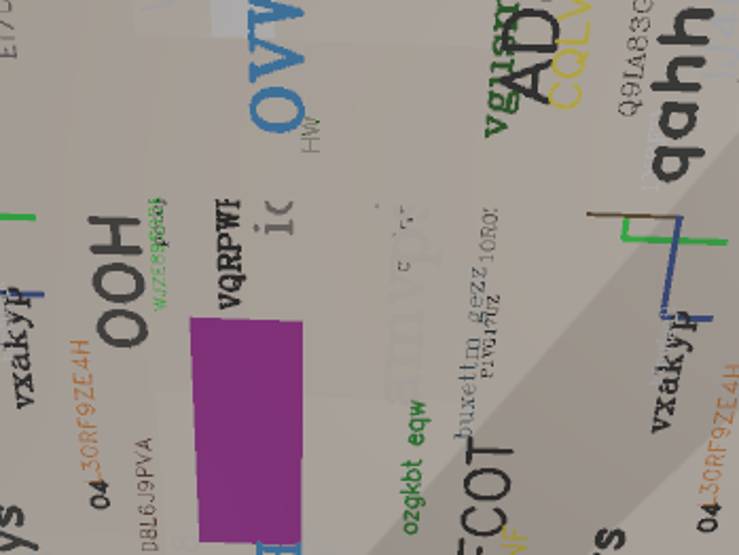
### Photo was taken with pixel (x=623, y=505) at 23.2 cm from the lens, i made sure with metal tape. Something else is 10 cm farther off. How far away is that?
33.2 cm

